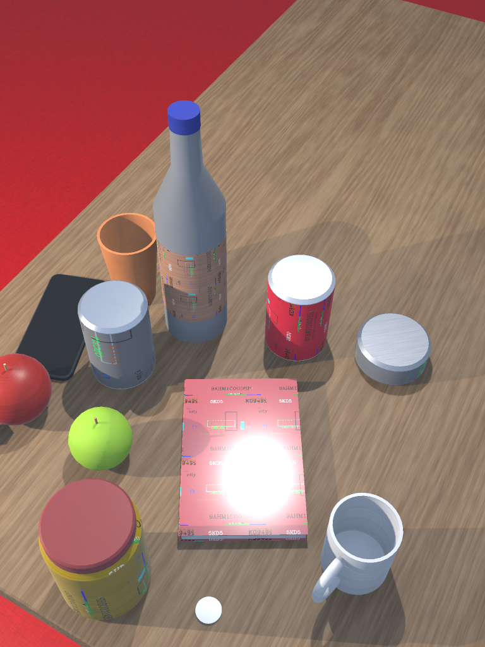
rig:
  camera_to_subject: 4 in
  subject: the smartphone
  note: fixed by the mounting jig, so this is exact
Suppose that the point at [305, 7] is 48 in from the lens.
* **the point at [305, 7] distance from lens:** 48 in.
